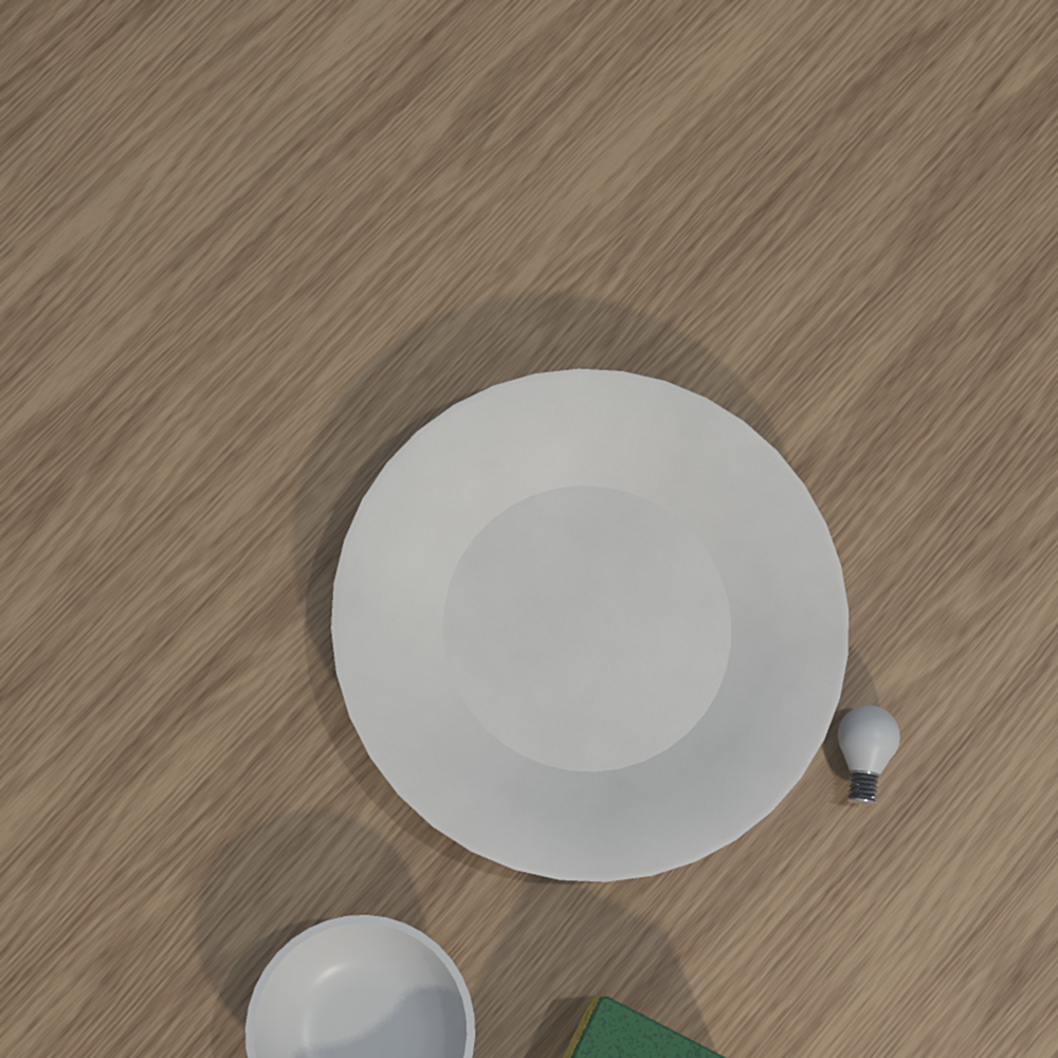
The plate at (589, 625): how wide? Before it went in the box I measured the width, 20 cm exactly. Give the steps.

Actual size ≈ 20.0 cm (from the question)
There's nothing to calculate: the width is 20.0 cm.
